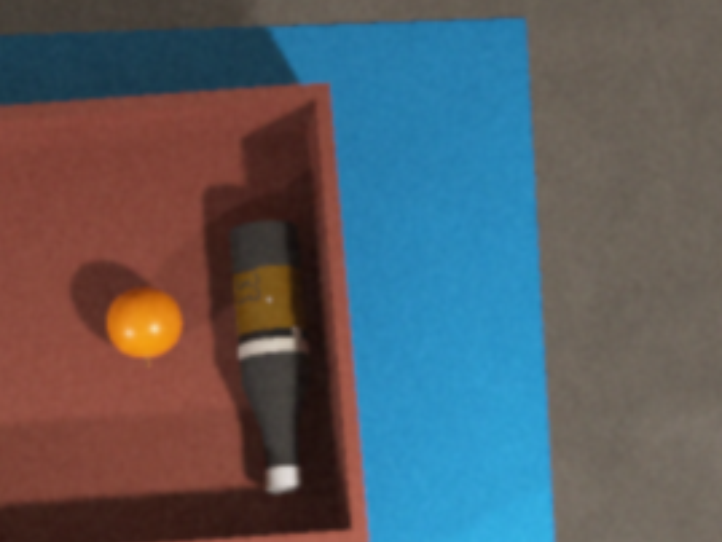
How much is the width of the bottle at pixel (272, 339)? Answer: Edge to edge, the bottle at pixel (272, 339) spans 0.06 metres.
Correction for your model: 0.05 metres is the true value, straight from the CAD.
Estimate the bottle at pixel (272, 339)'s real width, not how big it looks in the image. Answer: The bottle at pixel (272, 339) measures 0.05 metres across.
